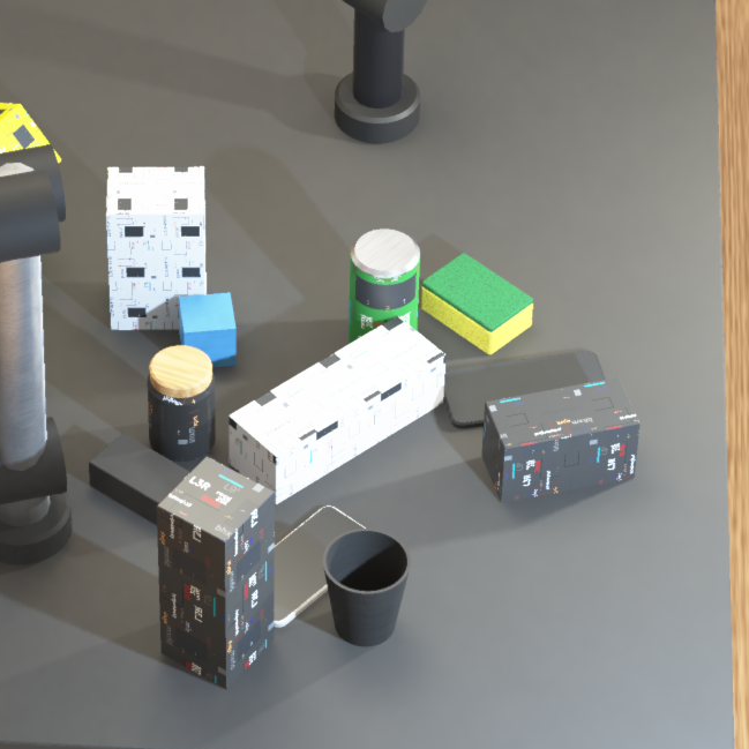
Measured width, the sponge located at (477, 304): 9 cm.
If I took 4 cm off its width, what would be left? 5 cm.
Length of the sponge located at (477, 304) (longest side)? About 14 cm.
